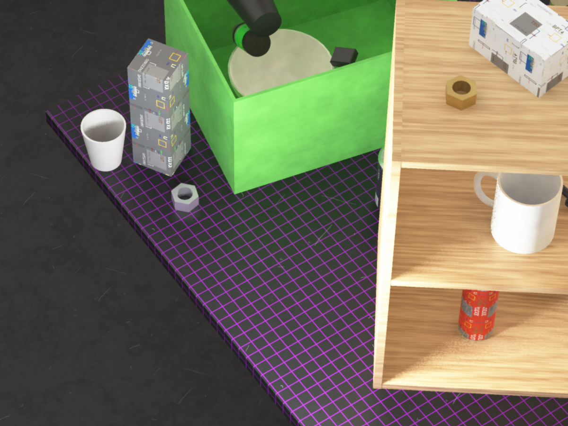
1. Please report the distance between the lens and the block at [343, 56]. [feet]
Around 11.4 ft.
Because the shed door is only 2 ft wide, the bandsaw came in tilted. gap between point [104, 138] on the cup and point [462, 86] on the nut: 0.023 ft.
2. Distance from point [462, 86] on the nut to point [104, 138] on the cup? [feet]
About 2.6 ft, going by the photo. Is 0.023 ft a typo?
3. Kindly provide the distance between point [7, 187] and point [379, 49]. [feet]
Around 3.9 ft.
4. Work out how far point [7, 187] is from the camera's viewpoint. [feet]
Around 14.8 ft.
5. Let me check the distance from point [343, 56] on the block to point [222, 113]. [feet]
Around 0.8 ft.
